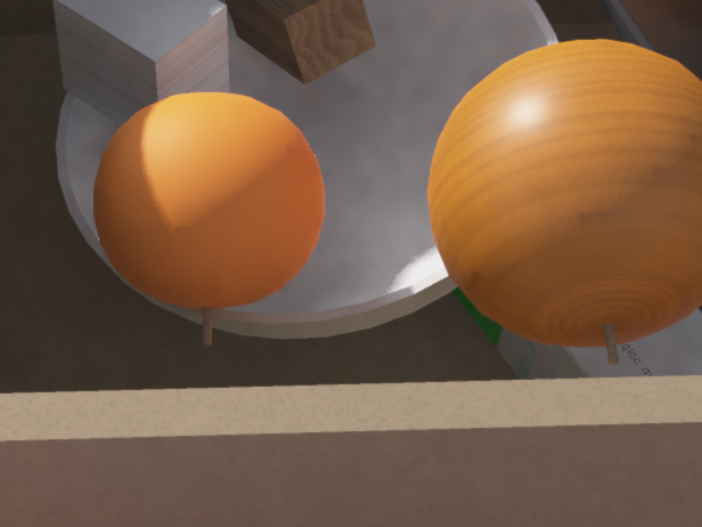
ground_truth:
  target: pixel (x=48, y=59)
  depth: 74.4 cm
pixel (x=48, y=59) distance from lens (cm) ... 74.4
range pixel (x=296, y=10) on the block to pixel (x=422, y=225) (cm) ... 8.1
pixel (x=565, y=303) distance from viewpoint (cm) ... 53.4
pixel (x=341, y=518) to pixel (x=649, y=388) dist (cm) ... 8.4
